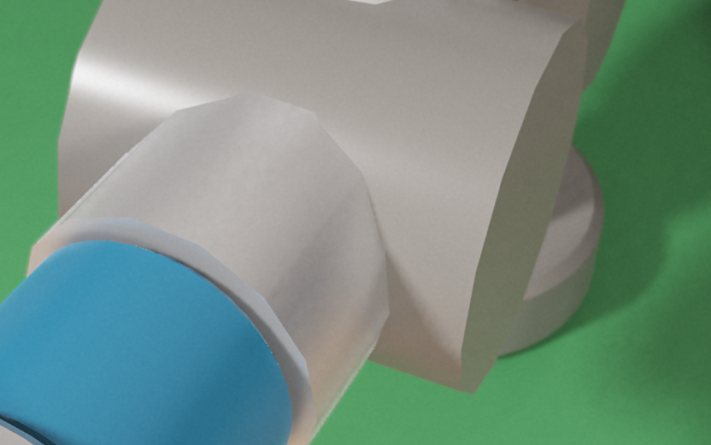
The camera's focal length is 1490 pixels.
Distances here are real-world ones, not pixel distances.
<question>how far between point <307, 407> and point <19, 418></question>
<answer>5.9 centimetres</answer>
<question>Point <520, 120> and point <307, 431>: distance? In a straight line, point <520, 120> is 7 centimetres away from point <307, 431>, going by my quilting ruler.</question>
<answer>7 centimetres</answer>
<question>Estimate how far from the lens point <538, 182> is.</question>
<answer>32.1 centimetres</answer>
